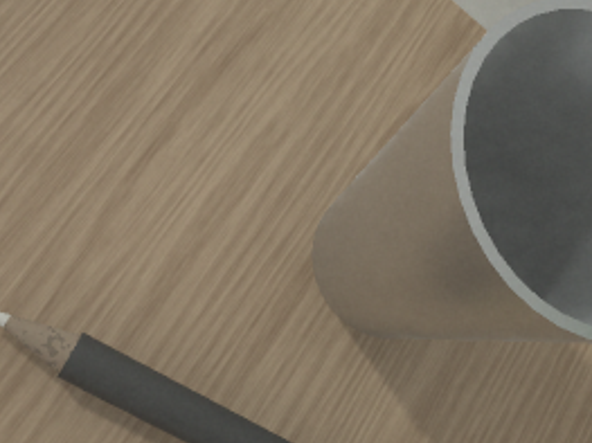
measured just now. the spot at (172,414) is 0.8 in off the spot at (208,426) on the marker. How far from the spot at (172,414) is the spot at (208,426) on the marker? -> 0.8 in
